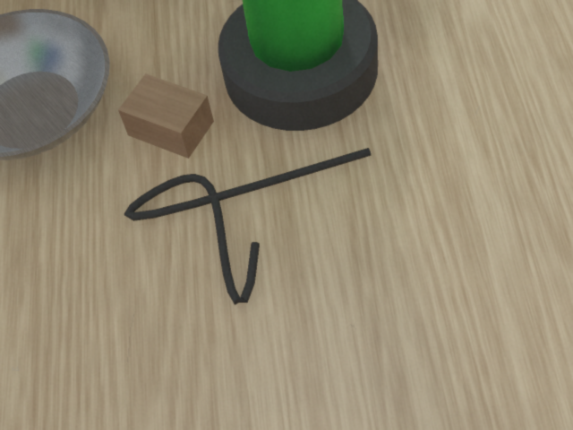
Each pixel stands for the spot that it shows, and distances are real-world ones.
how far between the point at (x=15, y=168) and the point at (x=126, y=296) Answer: 121 mm
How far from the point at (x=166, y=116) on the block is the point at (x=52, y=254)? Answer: 105 mm
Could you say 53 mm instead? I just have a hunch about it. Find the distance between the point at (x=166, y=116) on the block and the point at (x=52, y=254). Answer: 105 mm
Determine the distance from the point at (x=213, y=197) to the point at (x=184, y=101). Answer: 63 mm
